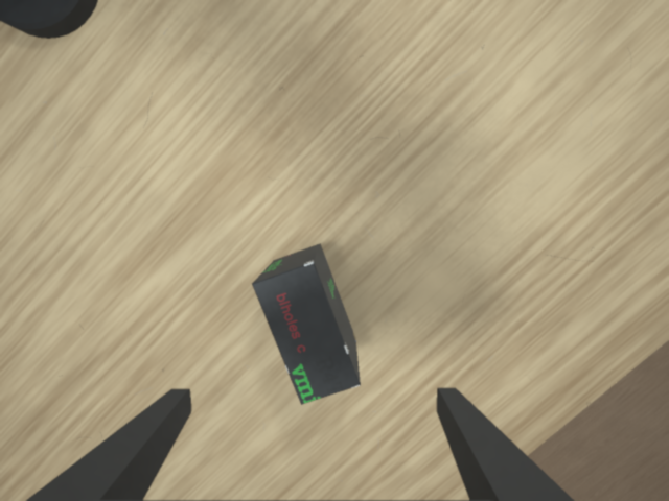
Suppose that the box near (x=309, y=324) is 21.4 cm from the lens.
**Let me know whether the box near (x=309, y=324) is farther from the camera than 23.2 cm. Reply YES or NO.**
NO

